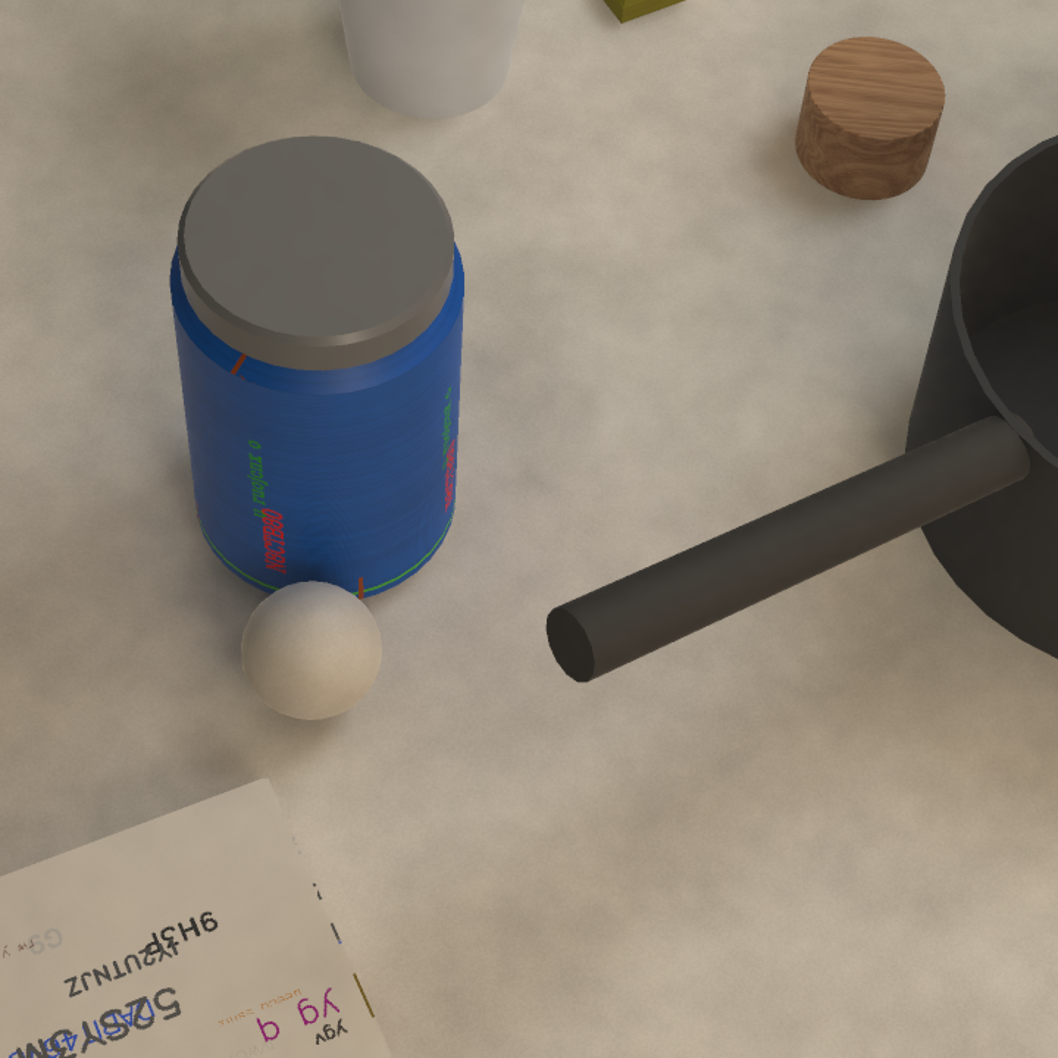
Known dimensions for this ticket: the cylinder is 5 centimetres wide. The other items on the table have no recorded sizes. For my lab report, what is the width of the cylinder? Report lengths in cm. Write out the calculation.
True span = 5.0 cm (given)
There's nothing to calculate: the width is 5.0 cm.
